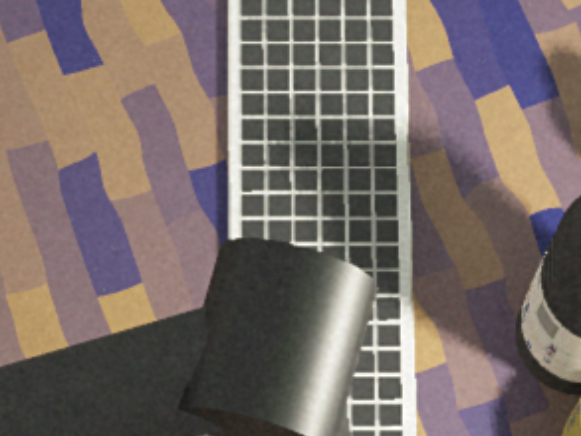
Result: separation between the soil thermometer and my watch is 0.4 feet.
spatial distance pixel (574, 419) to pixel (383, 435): 0.4 feet
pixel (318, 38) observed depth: 6.5 feet
